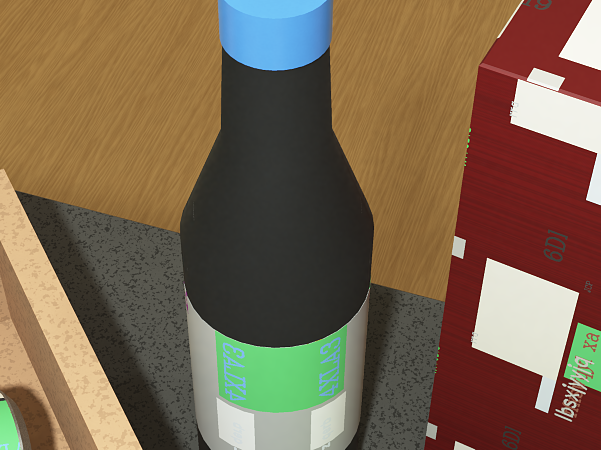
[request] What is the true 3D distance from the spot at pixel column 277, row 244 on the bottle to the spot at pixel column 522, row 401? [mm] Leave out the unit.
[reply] 132
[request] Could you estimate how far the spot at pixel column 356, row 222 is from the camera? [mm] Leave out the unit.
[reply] 391
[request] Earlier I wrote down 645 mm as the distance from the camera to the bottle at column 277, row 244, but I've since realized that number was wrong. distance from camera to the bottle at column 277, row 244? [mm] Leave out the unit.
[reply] 378
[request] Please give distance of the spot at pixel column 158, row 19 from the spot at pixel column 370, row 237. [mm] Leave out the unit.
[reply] 1805
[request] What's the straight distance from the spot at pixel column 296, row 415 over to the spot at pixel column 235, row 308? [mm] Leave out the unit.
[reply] 56
